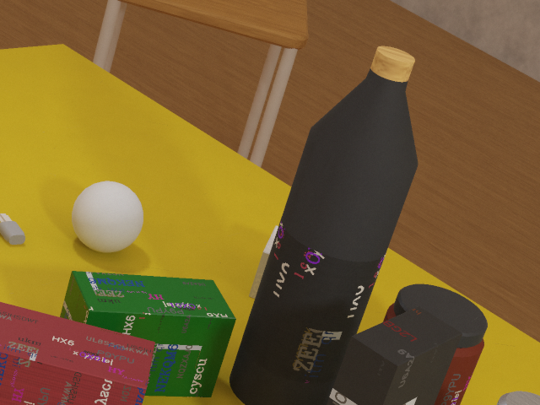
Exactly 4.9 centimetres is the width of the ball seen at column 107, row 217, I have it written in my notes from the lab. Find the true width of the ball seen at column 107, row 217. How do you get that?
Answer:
Actual span ≈ 4.9 cm (your figure)
Answer: 4.9 cm
